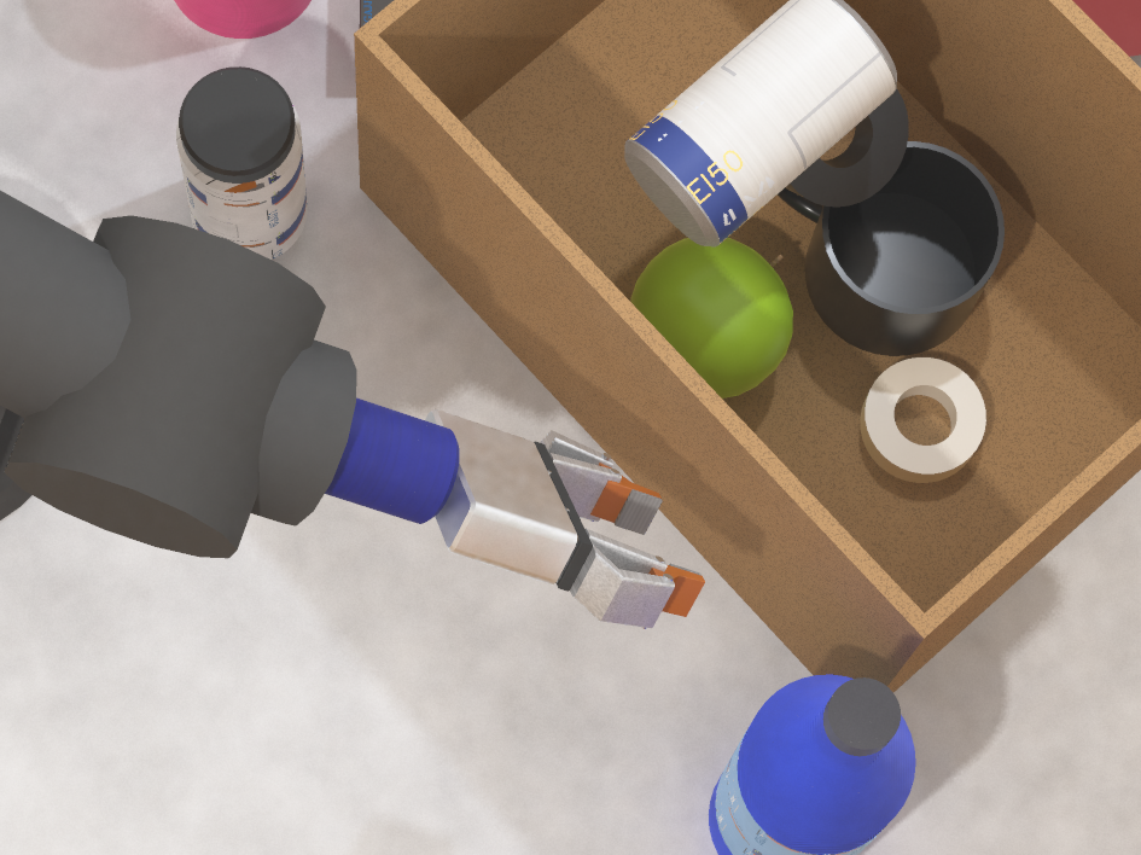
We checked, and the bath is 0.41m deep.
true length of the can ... 0.13m
